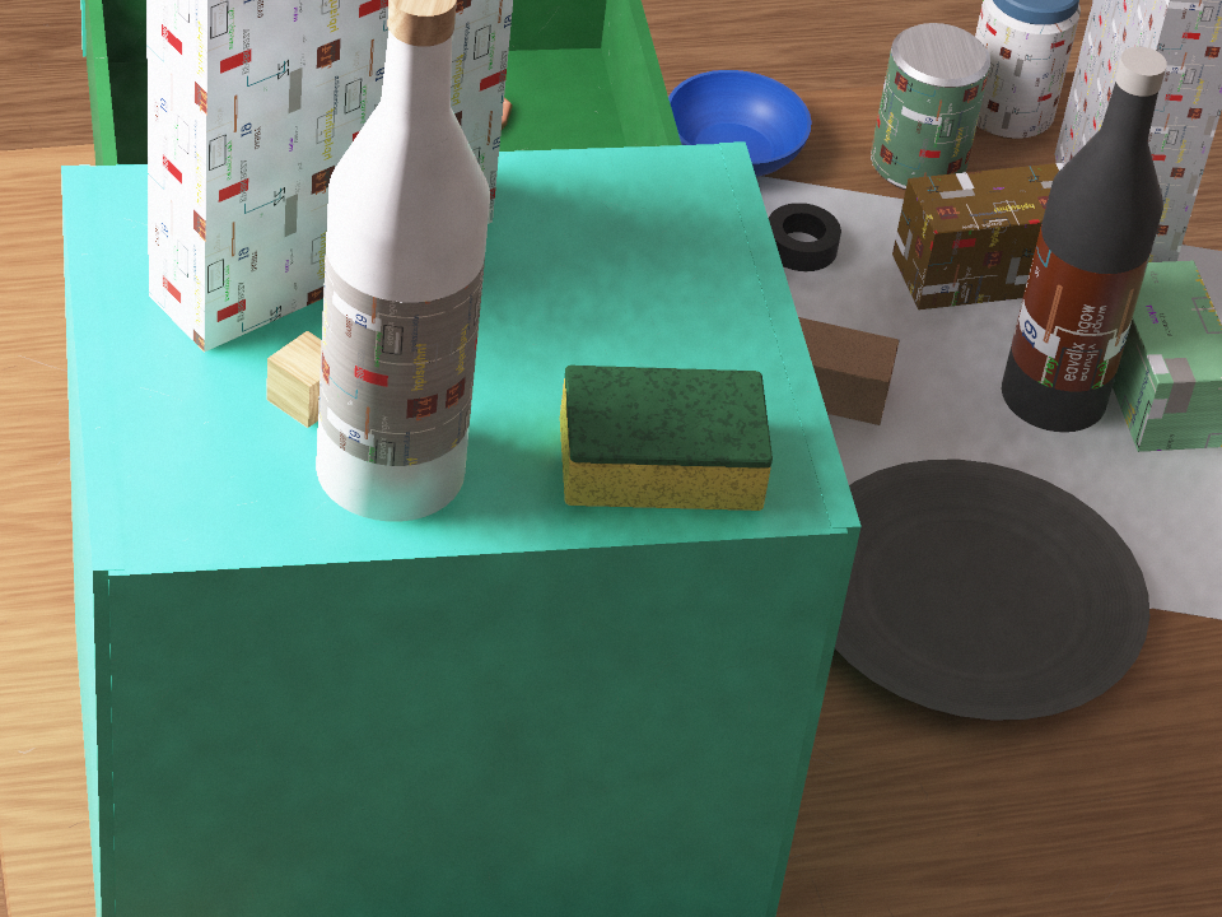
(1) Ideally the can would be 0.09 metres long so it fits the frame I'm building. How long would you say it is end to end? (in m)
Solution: about 0.11 metres
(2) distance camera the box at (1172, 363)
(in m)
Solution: about 2.24 metres
